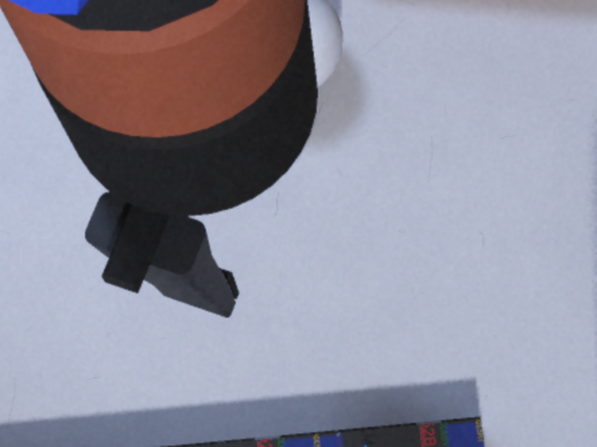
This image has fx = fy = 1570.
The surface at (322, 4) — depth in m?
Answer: 0.56
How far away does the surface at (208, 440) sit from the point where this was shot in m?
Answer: 0.55
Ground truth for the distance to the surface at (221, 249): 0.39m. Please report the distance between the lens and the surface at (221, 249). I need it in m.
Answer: 0.39
